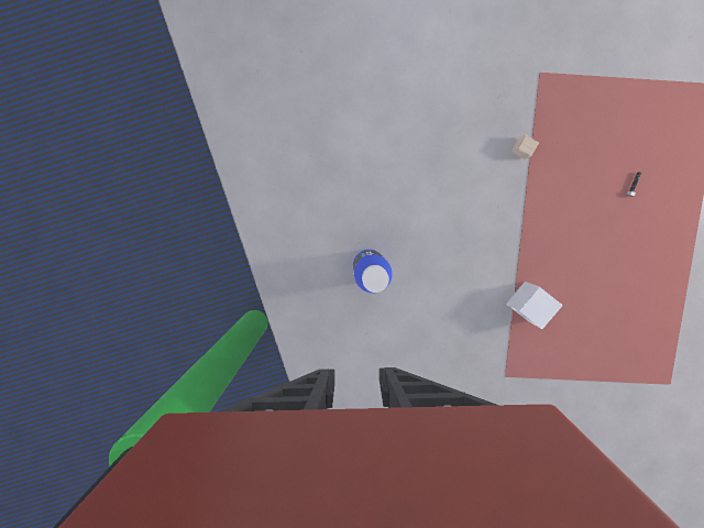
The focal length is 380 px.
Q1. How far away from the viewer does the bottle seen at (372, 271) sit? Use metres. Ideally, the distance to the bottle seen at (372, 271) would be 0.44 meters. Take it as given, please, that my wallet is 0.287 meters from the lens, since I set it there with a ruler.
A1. 0.427 meters

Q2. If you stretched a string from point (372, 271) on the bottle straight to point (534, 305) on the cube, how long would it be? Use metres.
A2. 0.248 meters

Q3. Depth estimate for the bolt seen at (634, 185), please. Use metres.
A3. 0.532 meters

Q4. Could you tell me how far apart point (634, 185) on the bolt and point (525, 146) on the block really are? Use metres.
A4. 0.173 meters

